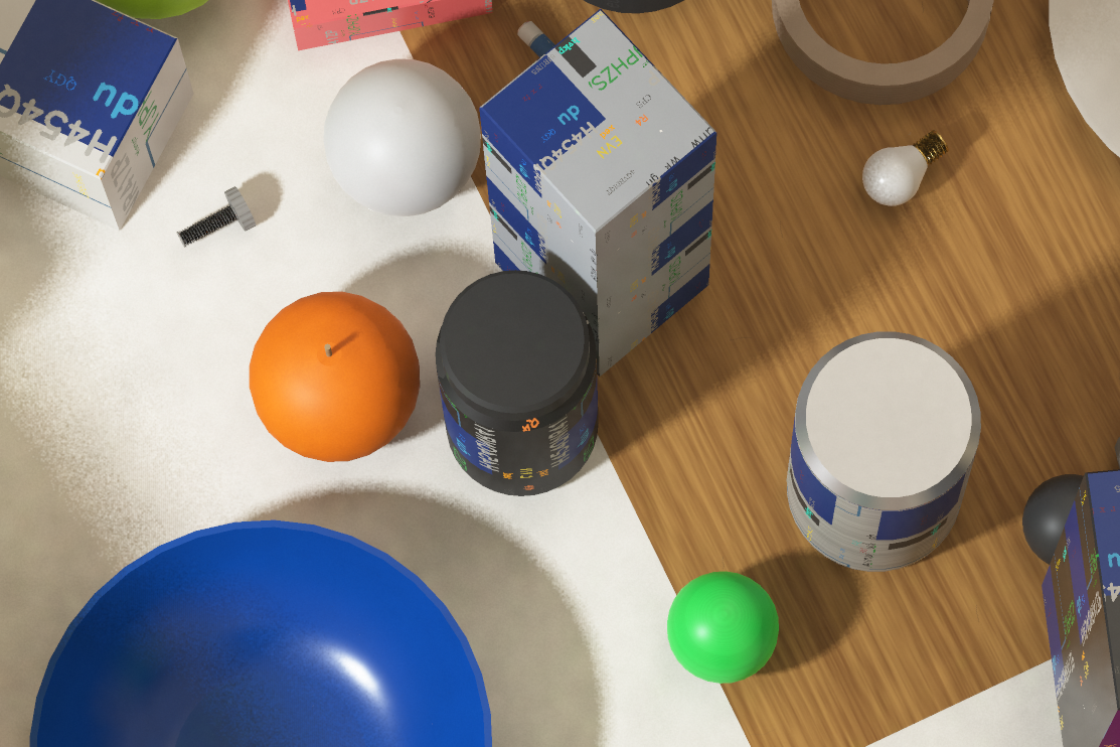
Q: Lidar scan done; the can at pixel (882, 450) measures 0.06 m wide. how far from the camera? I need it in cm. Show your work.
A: True span ≈ 6.0 cm, as given
Edges: (792, 438), (971, 465)
Apparent span = √((971 − 792)² + (465 − 438)²) = 181 px
Focal length ≈ 4260 px
Depth = focal length × true span ÷ apparent span = 4260 × 6.0 ÷ 181 = 141.2 cm
